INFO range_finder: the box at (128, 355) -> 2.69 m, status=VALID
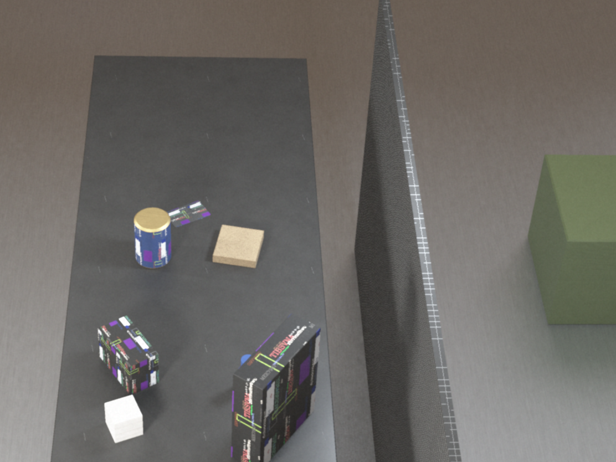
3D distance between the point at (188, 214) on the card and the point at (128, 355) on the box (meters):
0.5
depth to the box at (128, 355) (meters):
2.69
